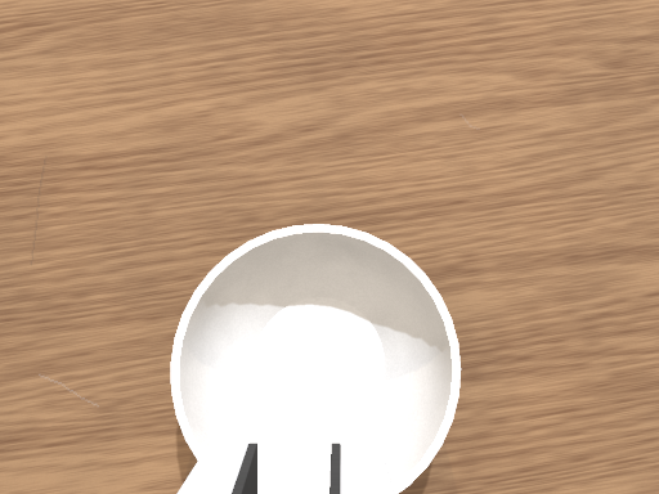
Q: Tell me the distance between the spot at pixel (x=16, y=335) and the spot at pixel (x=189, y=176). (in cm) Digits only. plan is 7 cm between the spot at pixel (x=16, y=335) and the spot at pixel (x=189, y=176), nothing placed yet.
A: 9.4
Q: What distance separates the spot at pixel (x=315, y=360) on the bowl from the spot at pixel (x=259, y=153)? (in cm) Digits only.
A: 9
